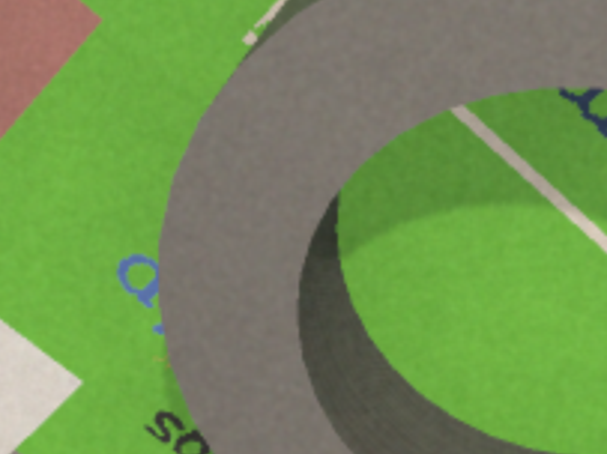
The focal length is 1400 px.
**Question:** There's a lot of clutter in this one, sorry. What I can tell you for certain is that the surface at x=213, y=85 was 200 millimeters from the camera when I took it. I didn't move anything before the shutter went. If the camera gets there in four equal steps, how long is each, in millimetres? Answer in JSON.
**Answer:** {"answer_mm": 50}

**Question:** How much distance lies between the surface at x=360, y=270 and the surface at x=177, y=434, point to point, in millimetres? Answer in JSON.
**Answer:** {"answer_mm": 47}

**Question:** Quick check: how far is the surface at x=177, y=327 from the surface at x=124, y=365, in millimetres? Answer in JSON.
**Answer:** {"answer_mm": 40}

